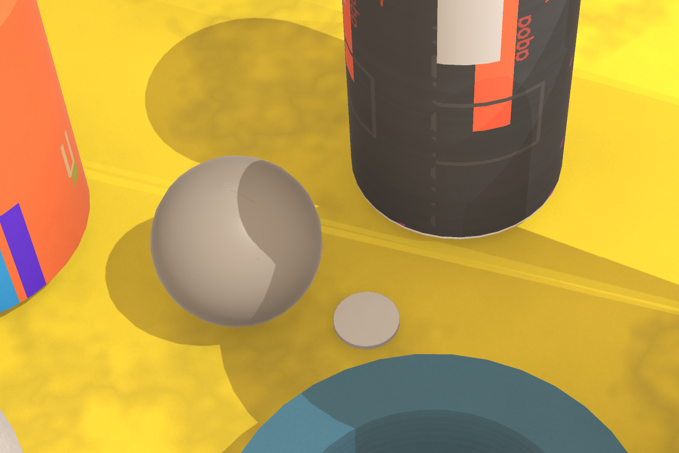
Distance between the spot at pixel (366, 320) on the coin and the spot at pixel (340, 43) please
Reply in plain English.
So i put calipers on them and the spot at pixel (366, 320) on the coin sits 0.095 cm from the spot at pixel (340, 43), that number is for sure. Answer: It looks closer to 11.7 cm, so I'd double-check that 0.095 cm.
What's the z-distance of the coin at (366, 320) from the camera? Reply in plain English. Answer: 42.4 cm or so.
